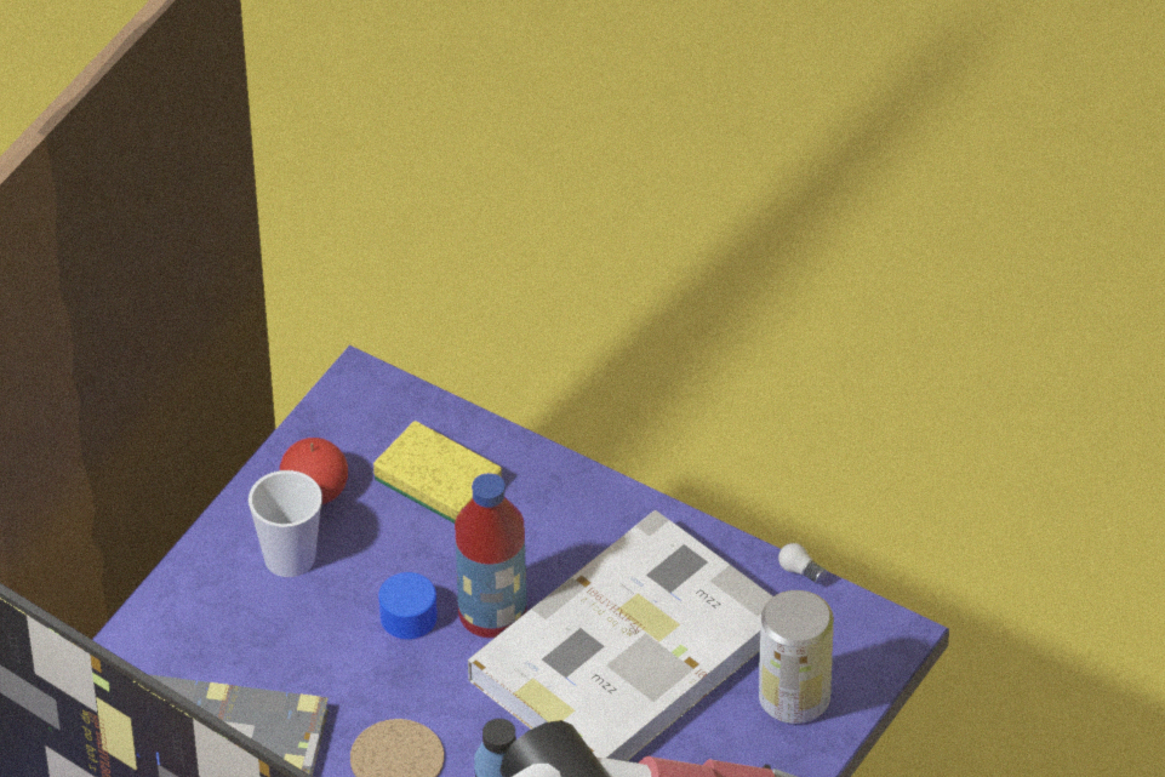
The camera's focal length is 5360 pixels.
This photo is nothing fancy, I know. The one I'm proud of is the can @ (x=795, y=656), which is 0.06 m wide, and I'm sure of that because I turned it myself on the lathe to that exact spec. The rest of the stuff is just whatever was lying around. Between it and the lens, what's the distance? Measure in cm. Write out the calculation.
Actual size ≈ 6.0 cm (given)
Edges: (761, 656), (832, 657)
Apparent size = √((832 - 761)² + (657 - 656)²) = 71 px
Distance from the camera = focal length · actual size / apparent size = 5360 · 6.0 / 71 = 453.0 cm
